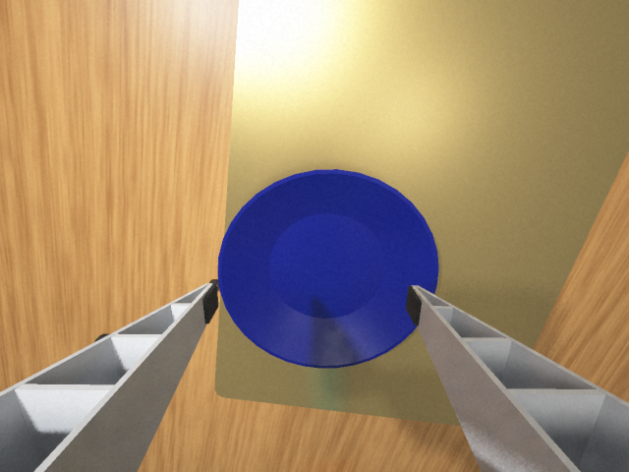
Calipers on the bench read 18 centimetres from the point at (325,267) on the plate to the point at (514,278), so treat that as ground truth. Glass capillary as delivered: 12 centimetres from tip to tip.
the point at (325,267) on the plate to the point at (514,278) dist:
18 centimetres
